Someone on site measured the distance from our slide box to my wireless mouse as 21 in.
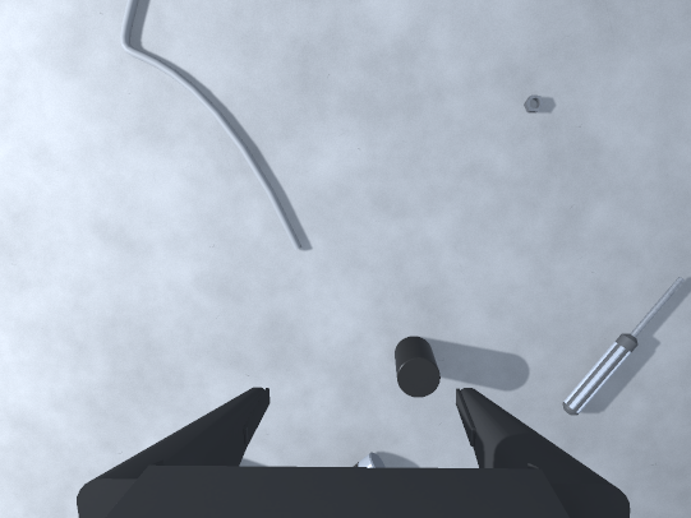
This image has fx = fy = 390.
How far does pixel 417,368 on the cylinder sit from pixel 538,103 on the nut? 7.3 in
